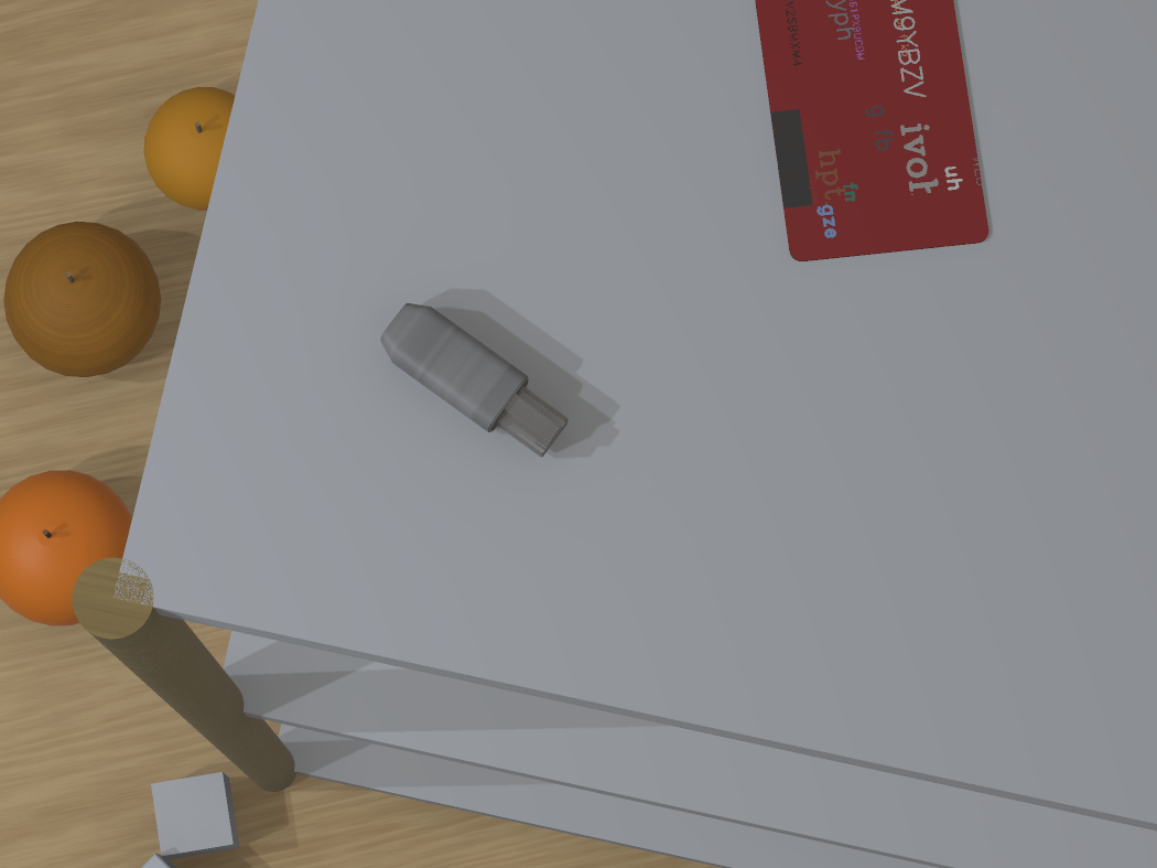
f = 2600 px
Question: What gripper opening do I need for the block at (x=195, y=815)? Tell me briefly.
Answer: Looks like 36 mm.

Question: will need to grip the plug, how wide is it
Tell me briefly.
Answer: The plug: about 18 mm.

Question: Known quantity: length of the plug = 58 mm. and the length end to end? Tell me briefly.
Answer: 58 mm end to end.

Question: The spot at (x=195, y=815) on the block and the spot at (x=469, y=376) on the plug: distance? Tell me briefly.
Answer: Straight line: 607 mm.

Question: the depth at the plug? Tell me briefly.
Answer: Depth: 745 mm.

